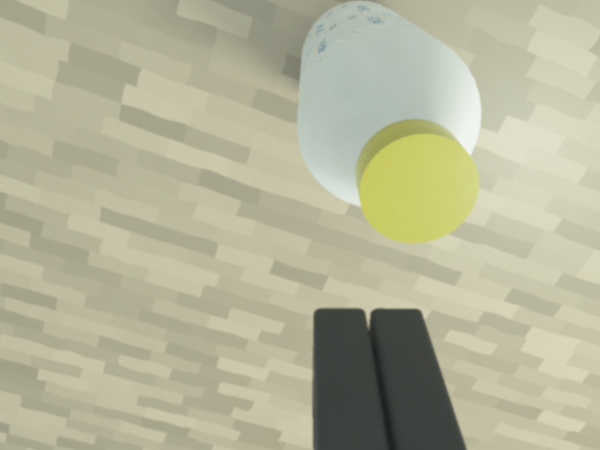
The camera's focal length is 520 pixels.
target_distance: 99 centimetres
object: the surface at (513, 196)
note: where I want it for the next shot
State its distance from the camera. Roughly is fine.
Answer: That's 33 centimetres.
